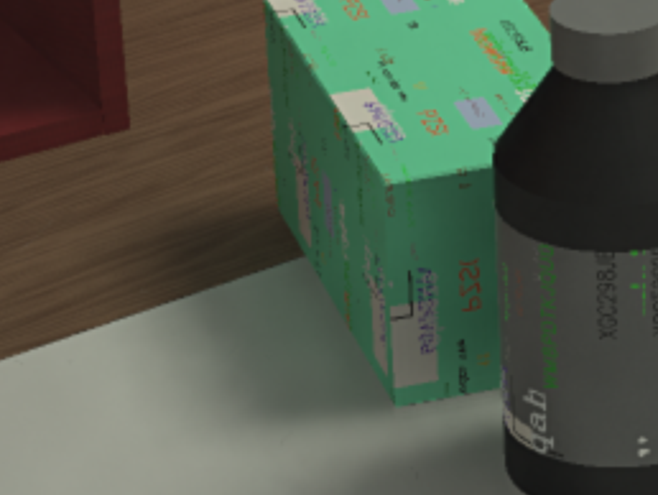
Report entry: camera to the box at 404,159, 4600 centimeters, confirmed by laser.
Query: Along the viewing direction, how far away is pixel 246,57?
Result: The camera is 133.4 centimeters from pixel 246,57.
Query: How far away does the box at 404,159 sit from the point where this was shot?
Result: It looks closer to 111.6 centimeters, so I'd double-check that 4600 centimeters.
